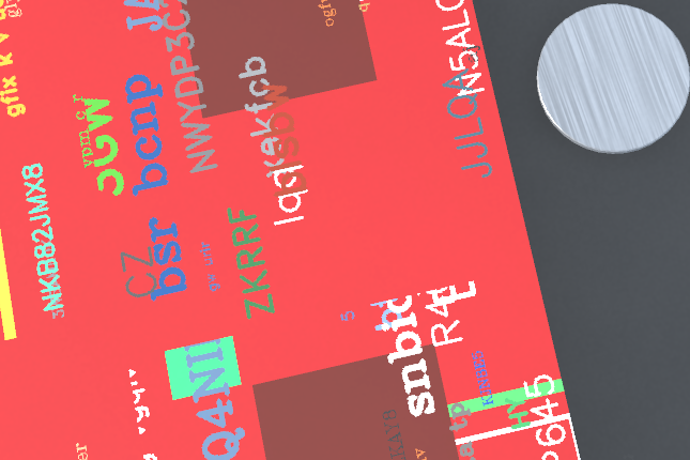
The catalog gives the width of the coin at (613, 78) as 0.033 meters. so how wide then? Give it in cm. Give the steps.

Actual size = 3.3 cm, as given
There's nothing to calculate: the width is 3.3 cm.
